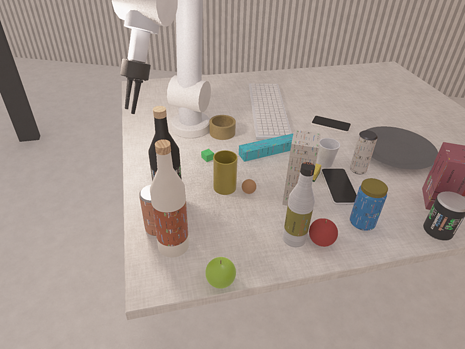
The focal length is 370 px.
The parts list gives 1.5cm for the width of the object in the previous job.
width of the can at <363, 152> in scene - 5cm
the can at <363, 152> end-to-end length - 14cm
